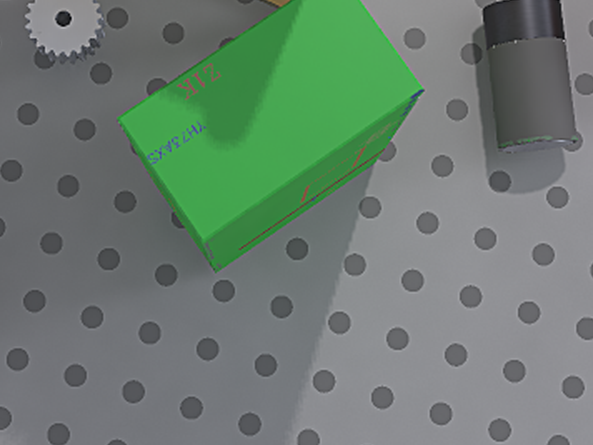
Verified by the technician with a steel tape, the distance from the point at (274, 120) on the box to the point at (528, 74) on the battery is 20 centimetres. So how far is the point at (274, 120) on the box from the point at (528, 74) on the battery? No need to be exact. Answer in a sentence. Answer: The 3D distance between the point at (274, 120) on the box and the point at (528, 74) on the battery comes to 20 centimetres.
